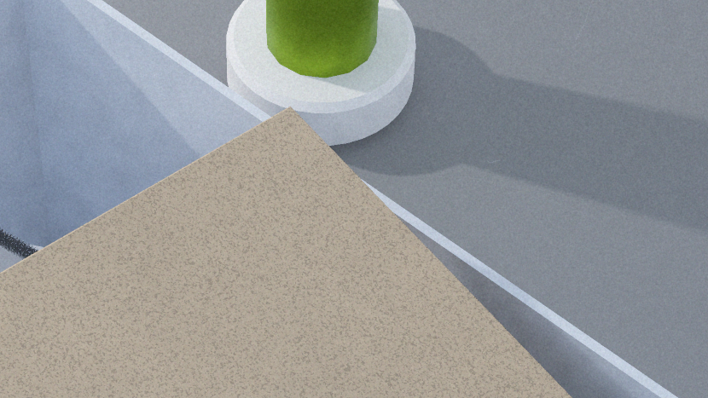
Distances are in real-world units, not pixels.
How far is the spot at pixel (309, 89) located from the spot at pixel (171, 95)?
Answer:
0.222 m
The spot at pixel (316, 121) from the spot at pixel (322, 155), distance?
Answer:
0.314 m
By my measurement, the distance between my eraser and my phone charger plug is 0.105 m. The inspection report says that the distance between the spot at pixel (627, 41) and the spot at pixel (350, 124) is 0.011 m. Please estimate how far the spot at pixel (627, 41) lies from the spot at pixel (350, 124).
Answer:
About 0.175 m, going by the photo. Is 0.011 m a typo?
